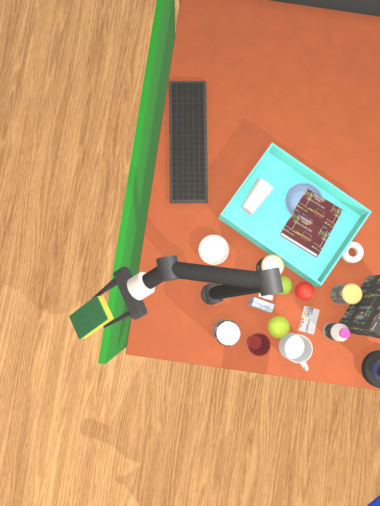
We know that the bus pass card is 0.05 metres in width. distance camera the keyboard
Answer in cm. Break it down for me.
Real span ≈ 12.8 cm
Edge pixels: (169, 142), (206, 141)
Span in pixels = √((206 - 169)² + (142 - 141)²) = 37 px
Focal length ≈ 470 px
Distance = focal length × real span / span in pixels = 470 × 12.8 / 37 = 162.6 cm
